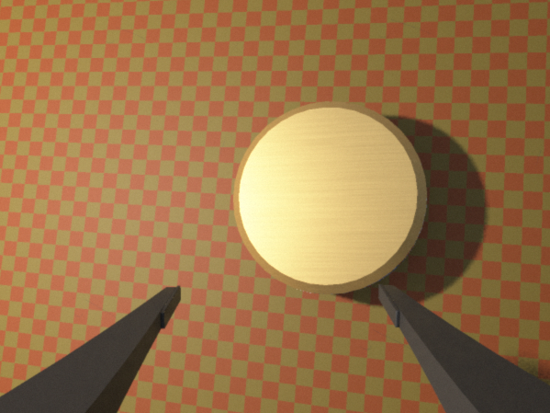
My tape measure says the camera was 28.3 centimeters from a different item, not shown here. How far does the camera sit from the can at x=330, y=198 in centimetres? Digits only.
23.4
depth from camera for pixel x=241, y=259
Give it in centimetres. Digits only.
27.6
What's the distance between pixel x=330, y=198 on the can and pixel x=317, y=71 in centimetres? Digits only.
7.9
